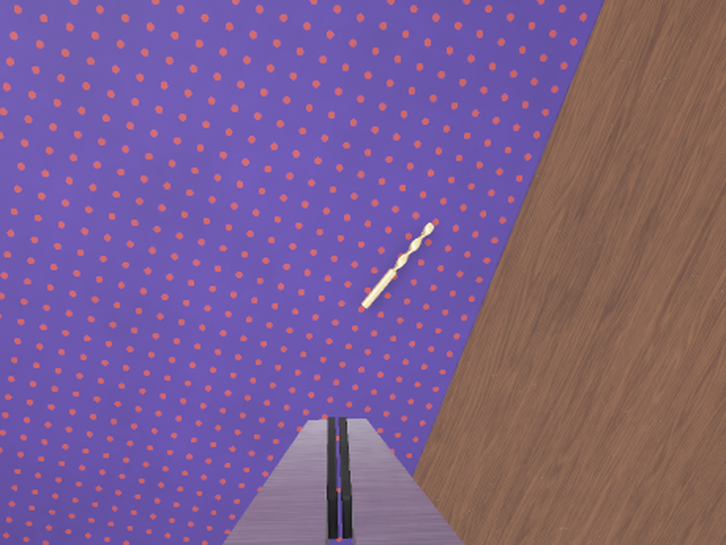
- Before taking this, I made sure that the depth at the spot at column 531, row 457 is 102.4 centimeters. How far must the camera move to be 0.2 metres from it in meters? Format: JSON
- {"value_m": 0.824}
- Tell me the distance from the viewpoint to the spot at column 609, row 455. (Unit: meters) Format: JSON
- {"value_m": 1.042}
